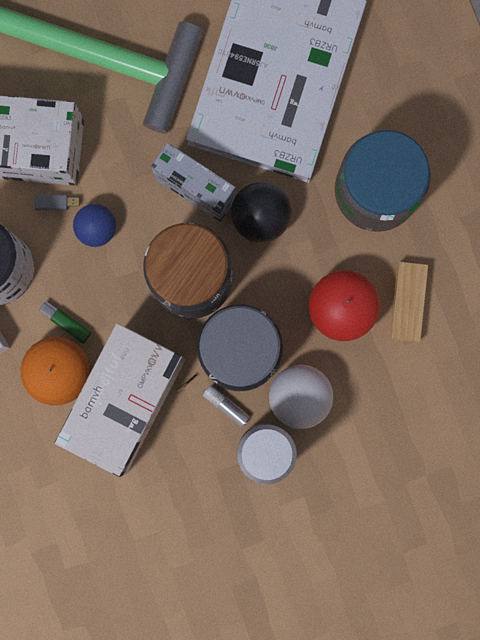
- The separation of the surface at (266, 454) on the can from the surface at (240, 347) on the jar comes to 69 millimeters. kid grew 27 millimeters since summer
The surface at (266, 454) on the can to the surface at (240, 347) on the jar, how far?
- 69 millimeters.
